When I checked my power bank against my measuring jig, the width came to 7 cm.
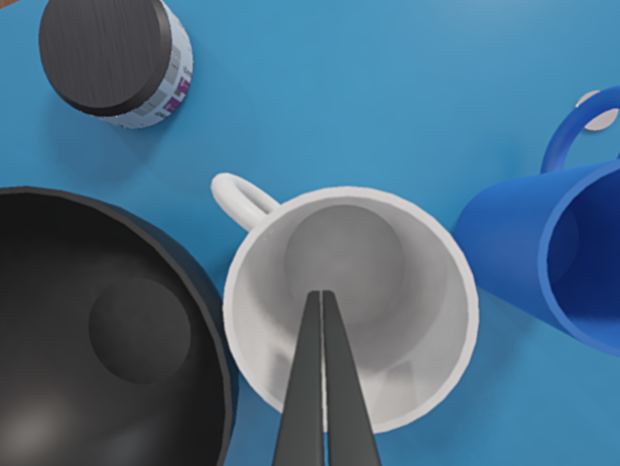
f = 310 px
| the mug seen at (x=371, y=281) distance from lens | 20 cm. |
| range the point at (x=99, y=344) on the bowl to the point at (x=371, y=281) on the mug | 20 cm. |
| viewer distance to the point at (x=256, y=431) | 22 cm. |
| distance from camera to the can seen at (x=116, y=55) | 18 cm. |
